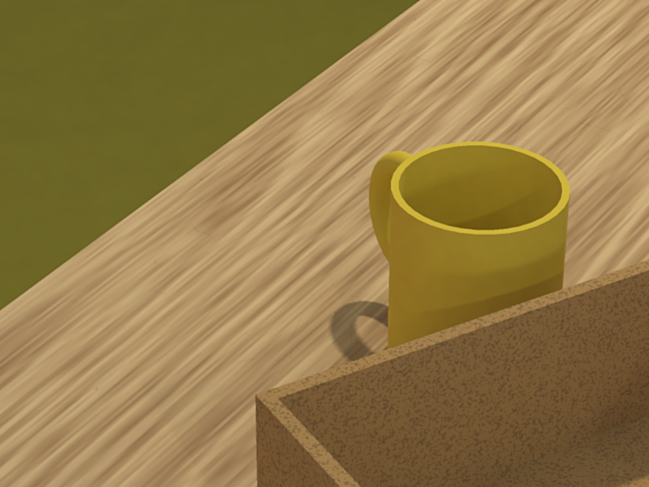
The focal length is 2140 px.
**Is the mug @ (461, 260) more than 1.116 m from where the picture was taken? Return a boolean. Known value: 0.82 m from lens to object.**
false

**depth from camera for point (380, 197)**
0.904 m

